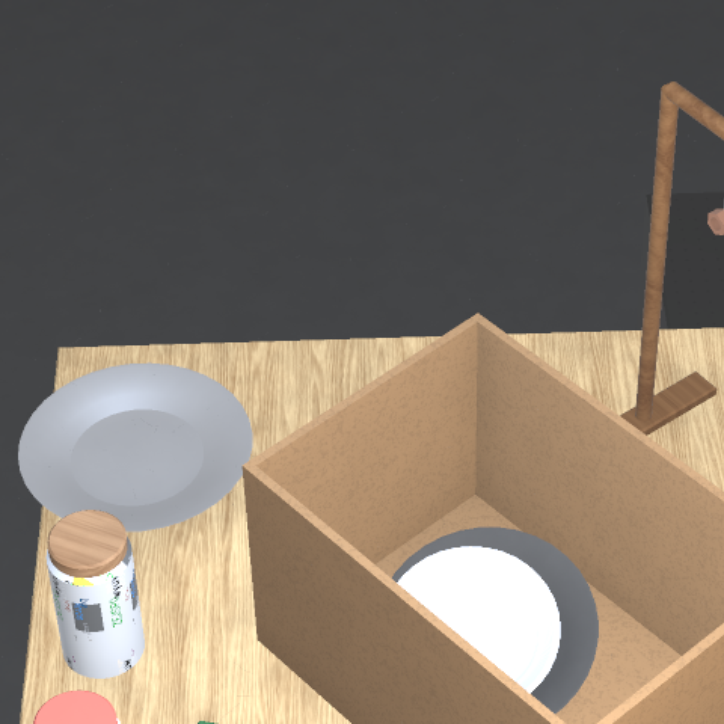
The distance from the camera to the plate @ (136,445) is 222cm.
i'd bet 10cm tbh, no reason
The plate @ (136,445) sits 222cm from the camera.
